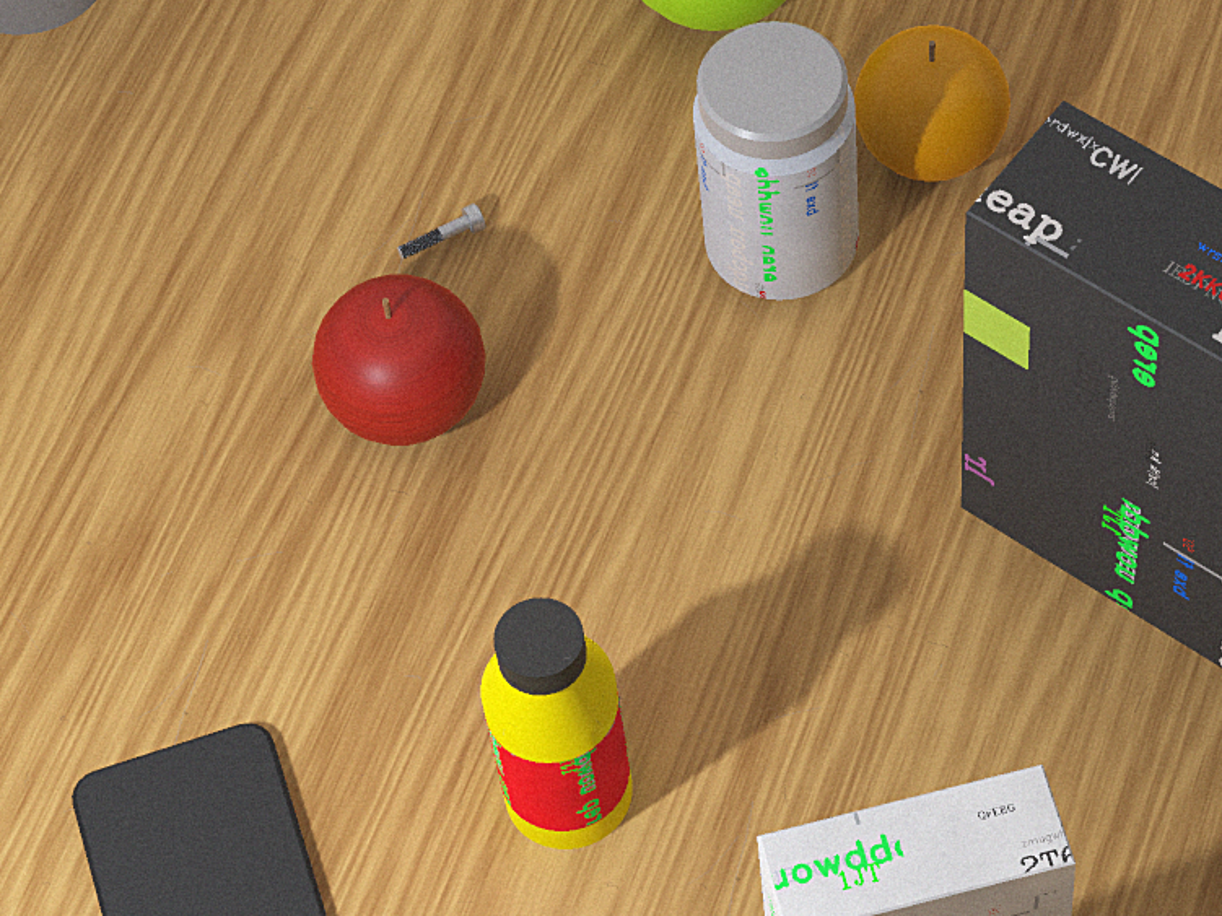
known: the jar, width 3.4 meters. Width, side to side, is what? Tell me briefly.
I think there's been a mix-up: it looks like 0.058 meters, not 3.4 meters.
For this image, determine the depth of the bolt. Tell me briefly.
Estimated at 1.395 meters.
